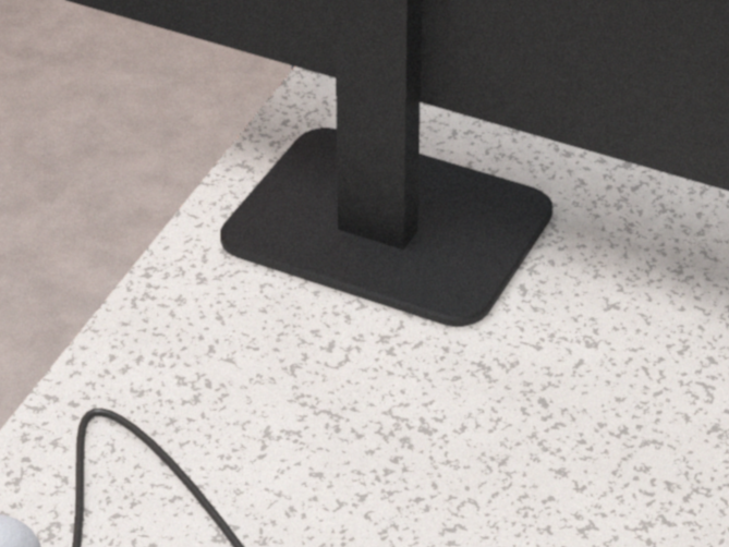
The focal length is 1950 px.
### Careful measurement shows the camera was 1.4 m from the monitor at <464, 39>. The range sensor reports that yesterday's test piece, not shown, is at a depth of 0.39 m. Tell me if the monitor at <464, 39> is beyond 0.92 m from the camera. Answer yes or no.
Yes

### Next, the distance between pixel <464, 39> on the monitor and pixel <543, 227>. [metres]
It comes to 0.21 m.

